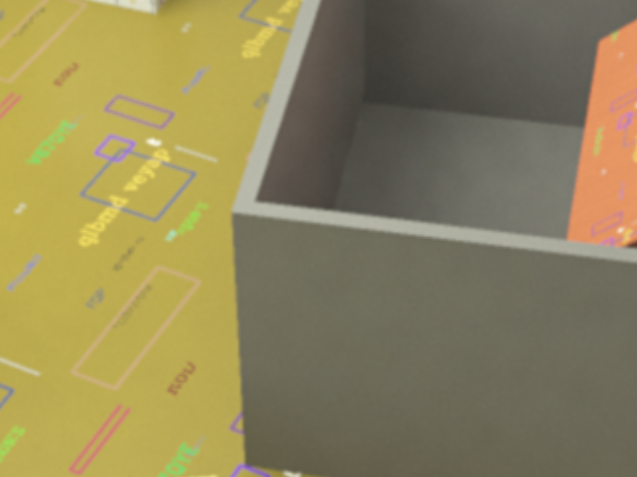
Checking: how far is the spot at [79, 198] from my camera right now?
The spot at [79, 198] sits about 110 centimeters away.
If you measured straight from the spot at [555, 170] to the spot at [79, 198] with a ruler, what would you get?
Close to 27 centimeters.
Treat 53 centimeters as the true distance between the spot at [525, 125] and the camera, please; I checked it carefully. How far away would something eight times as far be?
That would be 424 centimeters.
